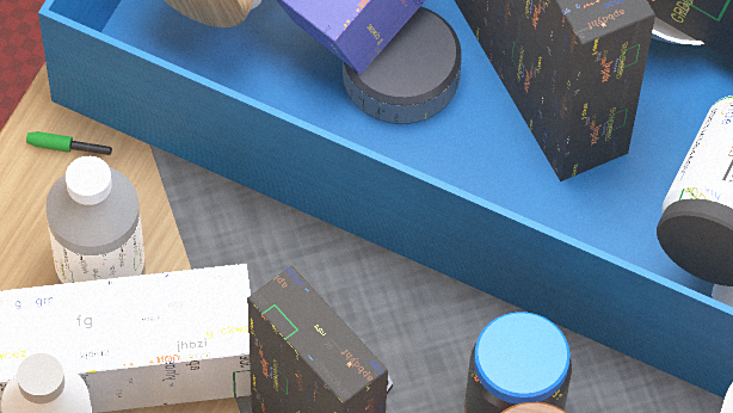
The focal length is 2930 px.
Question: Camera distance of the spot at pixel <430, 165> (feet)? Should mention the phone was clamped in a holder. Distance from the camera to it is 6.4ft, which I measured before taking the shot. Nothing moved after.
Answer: 6.4ft

